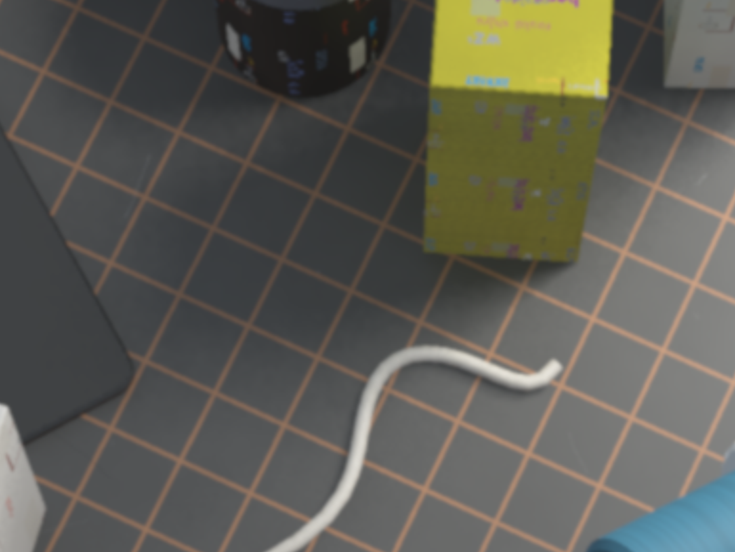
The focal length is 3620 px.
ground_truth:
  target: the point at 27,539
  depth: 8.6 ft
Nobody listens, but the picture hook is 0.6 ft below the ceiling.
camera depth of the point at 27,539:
8.6 ft
